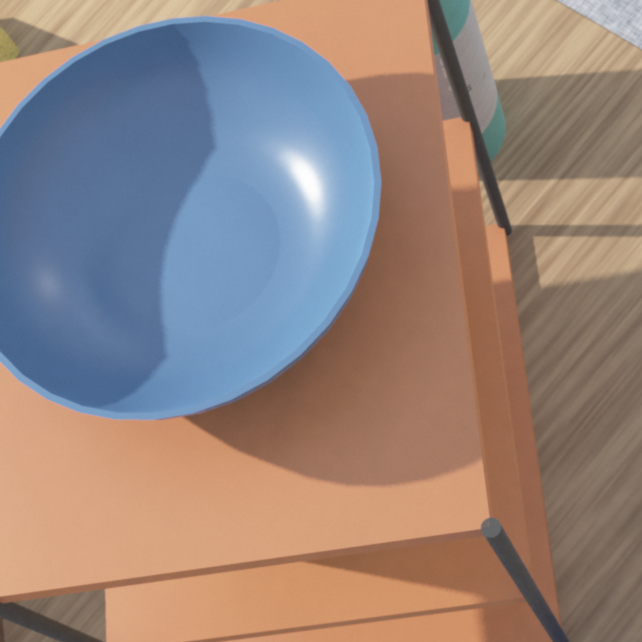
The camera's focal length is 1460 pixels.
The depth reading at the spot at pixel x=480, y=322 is 0.771 metres.
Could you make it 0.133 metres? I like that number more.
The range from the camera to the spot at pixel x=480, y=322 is 0.771 metres.
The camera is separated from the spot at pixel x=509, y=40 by 1.008 metres.
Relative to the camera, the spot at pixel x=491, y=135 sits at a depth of 0.955 metres.
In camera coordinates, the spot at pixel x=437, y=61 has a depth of 0.848 metres.
